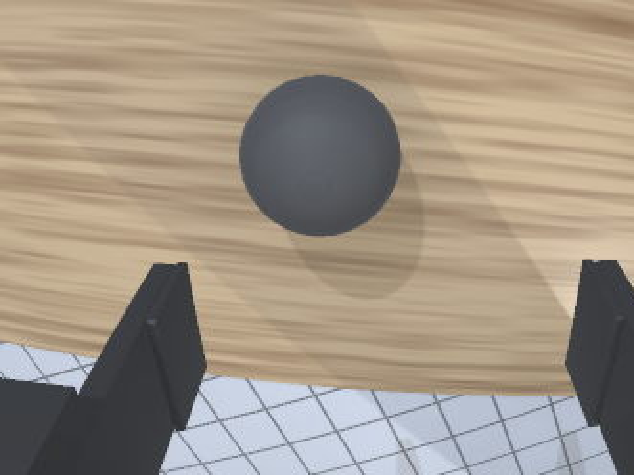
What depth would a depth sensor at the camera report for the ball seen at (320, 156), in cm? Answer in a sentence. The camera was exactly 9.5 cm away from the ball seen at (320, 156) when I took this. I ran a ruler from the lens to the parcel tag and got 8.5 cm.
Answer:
The depth is 9.5 cm.
